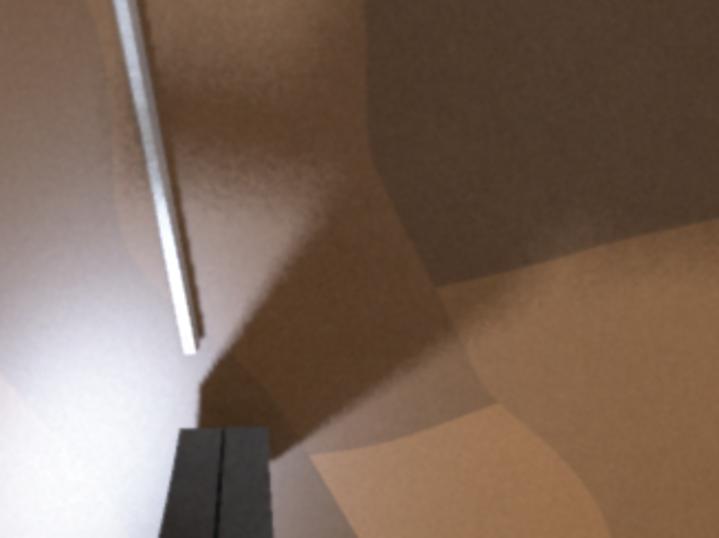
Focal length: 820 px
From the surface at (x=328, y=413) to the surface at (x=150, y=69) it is 6.3 centimetres.
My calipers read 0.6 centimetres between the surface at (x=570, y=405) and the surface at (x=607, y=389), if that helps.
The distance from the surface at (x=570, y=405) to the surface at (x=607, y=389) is 0.6 centimetres.
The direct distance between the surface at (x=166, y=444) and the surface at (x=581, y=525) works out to 7.2 centimetres.
